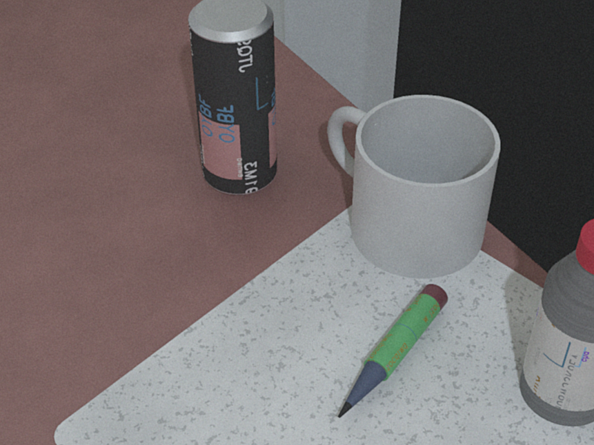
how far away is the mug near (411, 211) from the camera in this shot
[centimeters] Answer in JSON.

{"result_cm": 60}

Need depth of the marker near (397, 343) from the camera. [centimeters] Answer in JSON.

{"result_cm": 58.1}

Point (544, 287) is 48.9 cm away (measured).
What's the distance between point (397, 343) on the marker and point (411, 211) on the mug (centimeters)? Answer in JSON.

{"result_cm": 7.5}

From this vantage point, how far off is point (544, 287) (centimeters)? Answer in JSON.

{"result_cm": 48.9}

